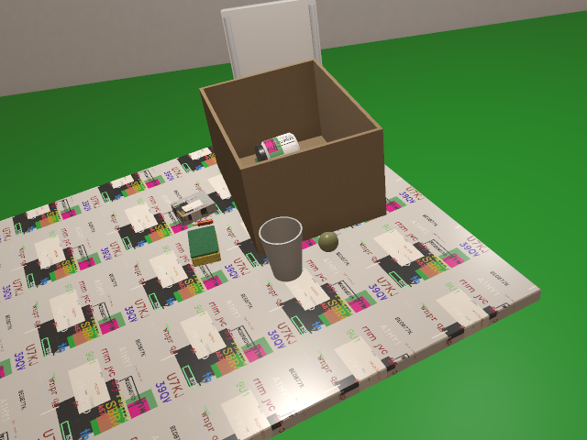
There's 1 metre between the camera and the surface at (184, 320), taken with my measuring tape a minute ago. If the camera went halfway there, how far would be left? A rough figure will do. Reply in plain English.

It works out to 0.5 metres.

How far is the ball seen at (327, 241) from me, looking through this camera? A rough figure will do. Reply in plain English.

In camera coordinates, the ball seen at (327, 241) has a depth of 1.1 metres.

